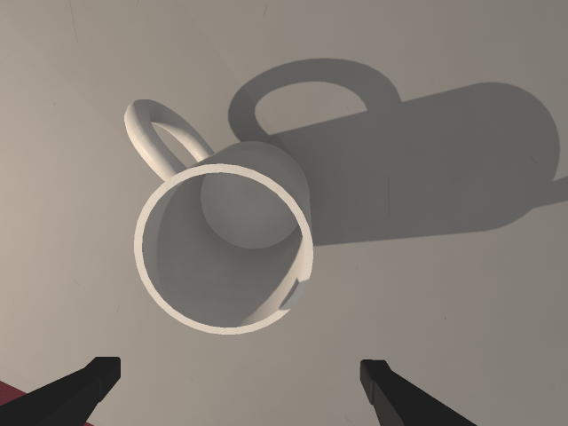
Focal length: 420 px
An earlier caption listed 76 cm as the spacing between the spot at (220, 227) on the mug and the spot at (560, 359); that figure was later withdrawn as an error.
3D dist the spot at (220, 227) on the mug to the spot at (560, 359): 23 cm
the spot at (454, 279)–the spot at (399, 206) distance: 6 cm
